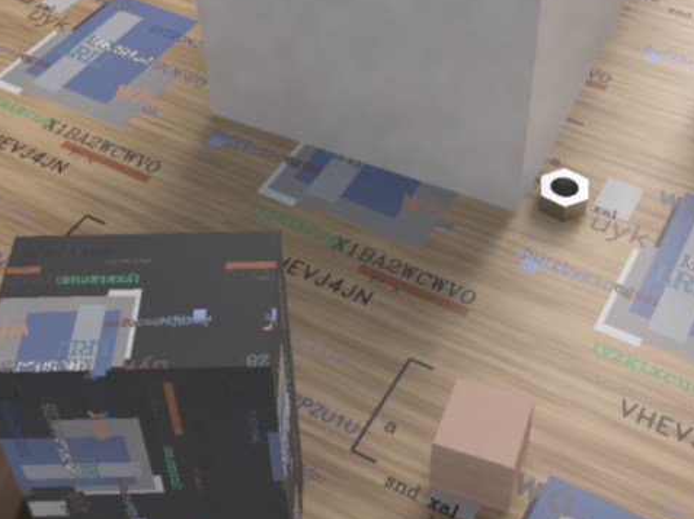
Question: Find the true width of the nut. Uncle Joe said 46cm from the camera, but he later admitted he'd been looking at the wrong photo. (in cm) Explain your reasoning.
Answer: Depth ≈ 61.9 cm
Opposite edges: (540, 195), (587, 195)
Size in pixels = 587 - 540 = 47 px
Focal length ≈ 1120 px
Real size = depth * size in pixels / focal length = 61.9 * 47 / 1120 = 2.6 cm
